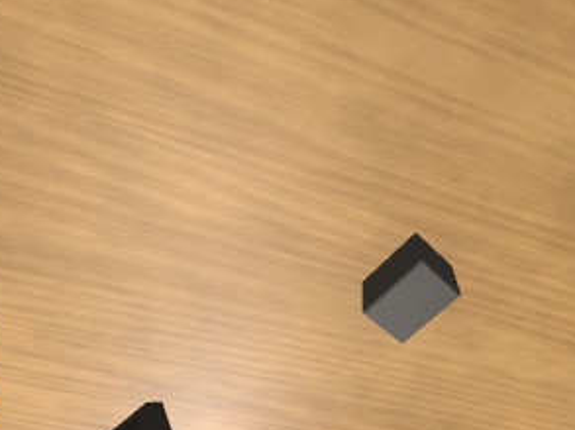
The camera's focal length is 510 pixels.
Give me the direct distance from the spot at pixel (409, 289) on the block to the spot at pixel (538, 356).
10.3 cm

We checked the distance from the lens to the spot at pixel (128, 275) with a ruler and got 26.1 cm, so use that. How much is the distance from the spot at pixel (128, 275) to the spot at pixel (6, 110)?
7.9 cm

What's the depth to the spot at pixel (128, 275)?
26.1 cm

